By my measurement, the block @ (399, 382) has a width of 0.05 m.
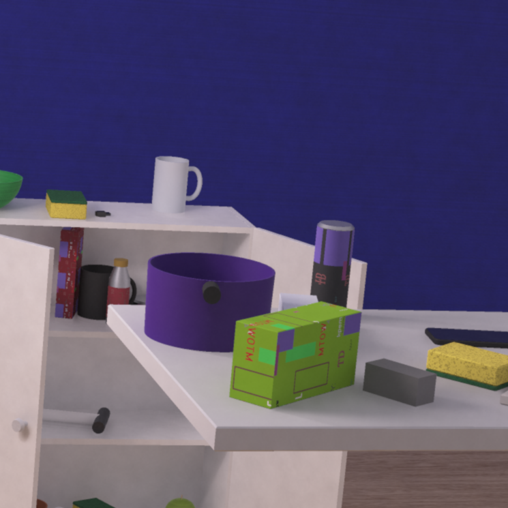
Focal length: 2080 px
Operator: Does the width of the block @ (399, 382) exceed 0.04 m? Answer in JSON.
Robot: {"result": true}
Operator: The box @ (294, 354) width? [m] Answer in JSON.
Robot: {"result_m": 0.12}
